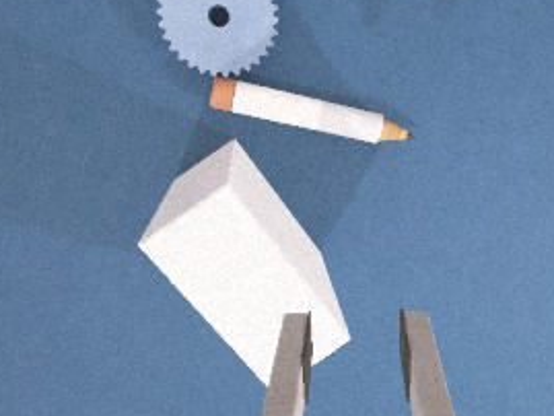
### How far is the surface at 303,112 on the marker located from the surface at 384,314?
Just about 13.4 cm.

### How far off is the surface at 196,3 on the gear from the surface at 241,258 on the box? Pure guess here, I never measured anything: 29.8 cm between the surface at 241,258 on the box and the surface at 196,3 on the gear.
12.1 cm or so.

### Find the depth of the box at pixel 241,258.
Around 18.4 cm.

